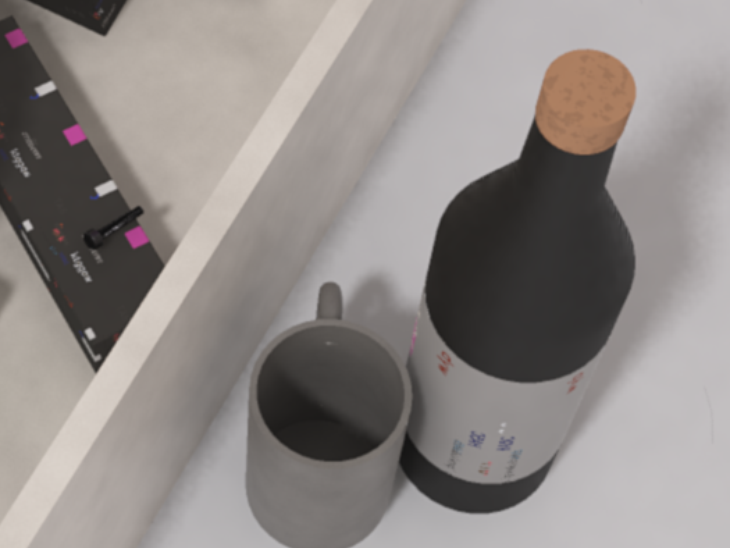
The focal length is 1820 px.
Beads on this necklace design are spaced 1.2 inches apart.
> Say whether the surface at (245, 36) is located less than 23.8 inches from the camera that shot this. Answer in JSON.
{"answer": false}
